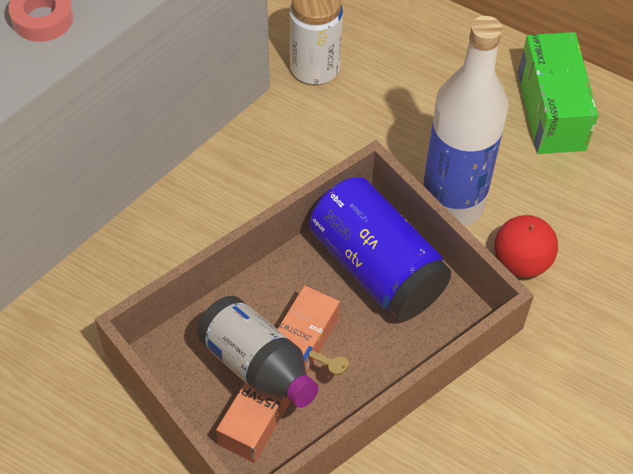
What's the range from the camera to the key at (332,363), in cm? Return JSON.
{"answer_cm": 125}
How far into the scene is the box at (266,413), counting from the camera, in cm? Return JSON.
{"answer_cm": 123.2}
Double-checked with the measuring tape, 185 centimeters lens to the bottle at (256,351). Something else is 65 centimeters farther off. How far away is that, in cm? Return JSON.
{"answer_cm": 250}
